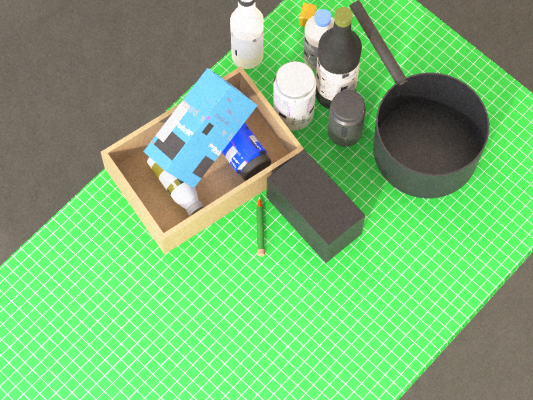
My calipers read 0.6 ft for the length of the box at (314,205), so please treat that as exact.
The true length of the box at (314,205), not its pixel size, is 0.6 ft.
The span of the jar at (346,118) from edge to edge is 0.2 ft.
